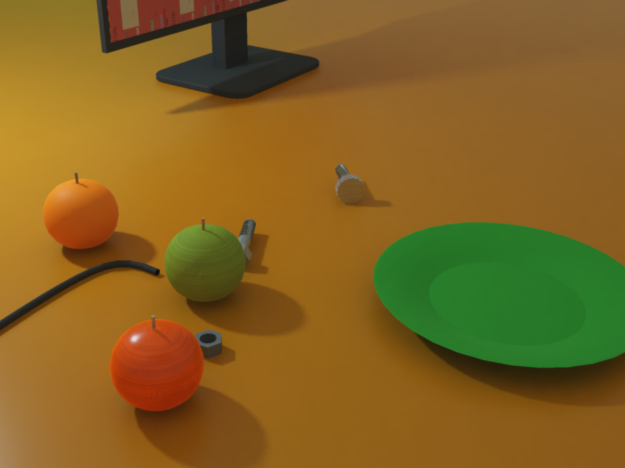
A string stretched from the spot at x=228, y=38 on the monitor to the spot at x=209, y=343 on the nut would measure 68.8 centimeters.
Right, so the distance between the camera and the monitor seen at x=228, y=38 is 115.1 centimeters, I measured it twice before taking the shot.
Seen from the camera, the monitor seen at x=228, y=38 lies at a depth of 115.1 centimeters.
